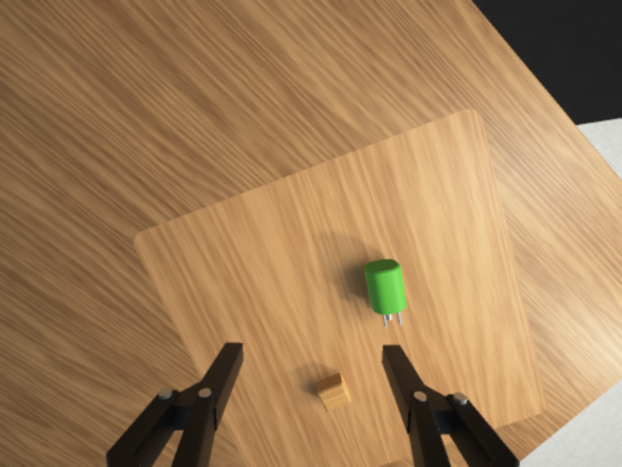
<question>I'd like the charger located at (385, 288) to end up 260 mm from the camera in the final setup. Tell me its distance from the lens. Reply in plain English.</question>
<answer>The depth at the charger located at (385, 288) is 244 mm.</answer>
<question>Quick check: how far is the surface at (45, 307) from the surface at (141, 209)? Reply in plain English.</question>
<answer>In the real scene, the surface at (45, 307) and the surface at (141, 209) are separated by 128 mm, point to point.</answer>
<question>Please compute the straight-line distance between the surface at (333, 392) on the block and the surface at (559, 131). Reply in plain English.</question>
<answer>The 3D distance between the surface at (333, 392) on the block and the surface at (559, 131) comes to 296 mm.</answer>
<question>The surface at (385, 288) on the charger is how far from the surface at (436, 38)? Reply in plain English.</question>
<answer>From the surface at (385, 288) on the charger to the surface at (436, 38) it is 199 mm.</answer>
